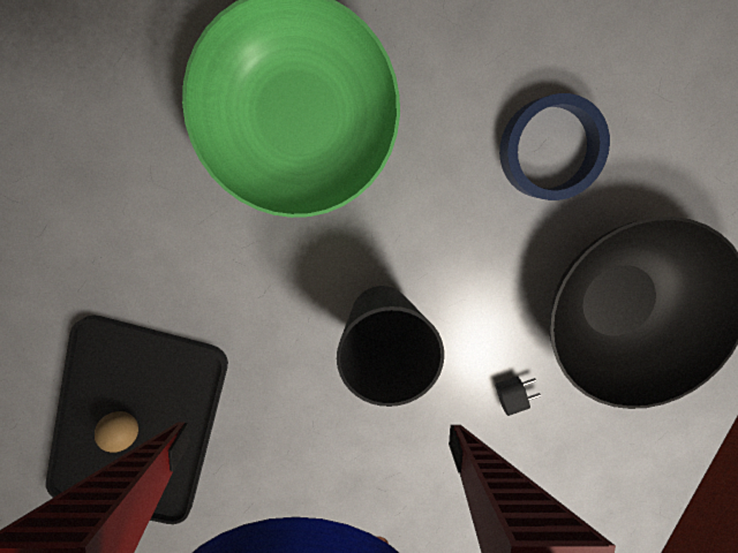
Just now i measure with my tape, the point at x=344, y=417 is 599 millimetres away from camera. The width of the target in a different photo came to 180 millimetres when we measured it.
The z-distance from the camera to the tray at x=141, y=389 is 572 millimetres.
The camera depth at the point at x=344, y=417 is 599 millimetres.
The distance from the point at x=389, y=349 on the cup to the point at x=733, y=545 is 2035 millimetres.
